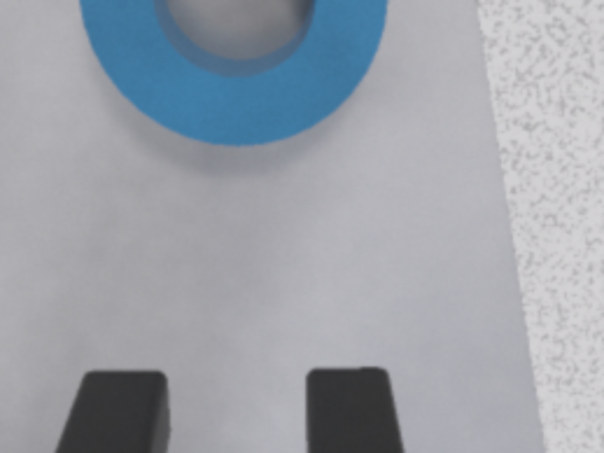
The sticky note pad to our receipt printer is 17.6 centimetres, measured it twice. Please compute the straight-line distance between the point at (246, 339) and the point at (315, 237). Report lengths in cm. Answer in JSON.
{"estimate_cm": 3.2}
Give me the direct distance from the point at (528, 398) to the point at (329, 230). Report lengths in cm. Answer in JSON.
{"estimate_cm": 6.9}
